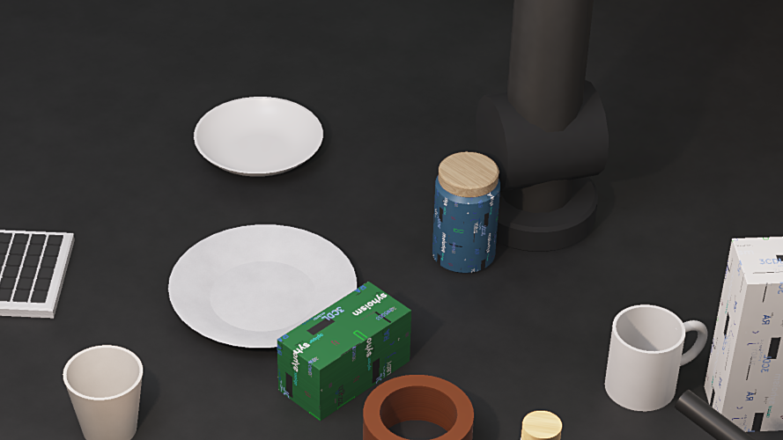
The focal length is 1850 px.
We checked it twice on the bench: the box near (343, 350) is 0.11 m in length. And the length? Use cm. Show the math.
Physical size = 11.0 cm (your figure)
So the length is 11.0 cm.
